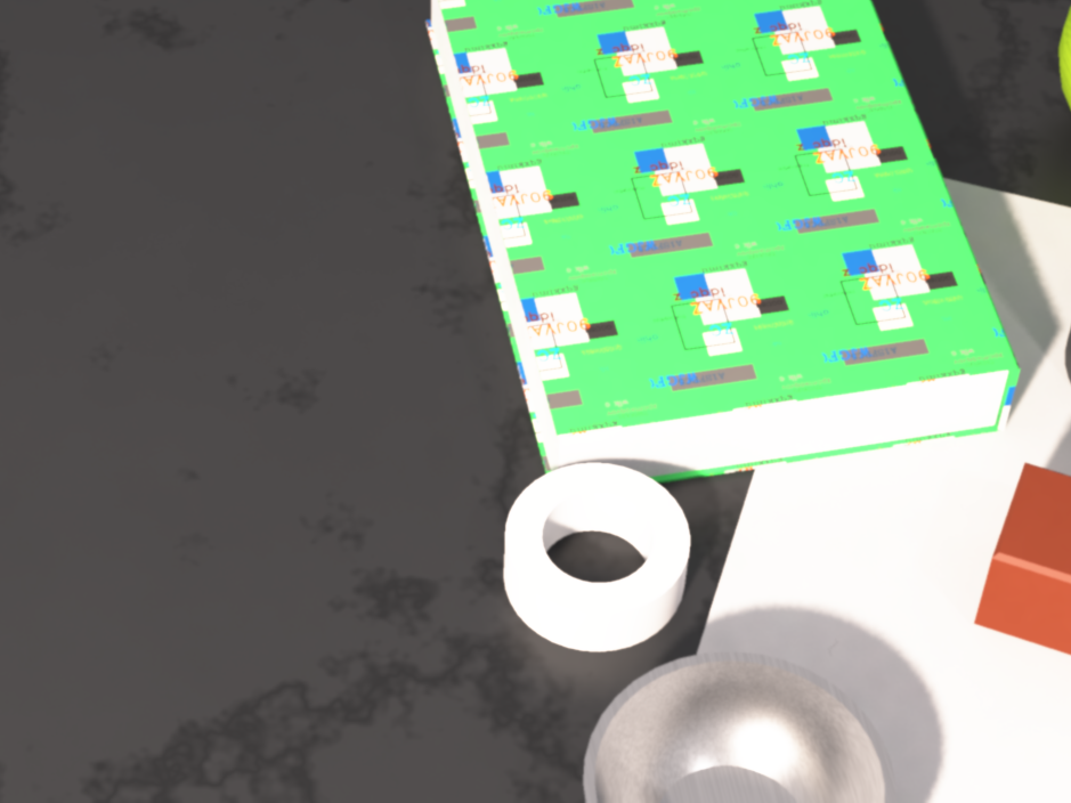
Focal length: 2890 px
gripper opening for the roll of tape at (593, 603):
5 cm
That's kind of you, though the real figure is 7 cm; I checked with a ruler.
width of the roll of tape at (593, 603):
7 cm
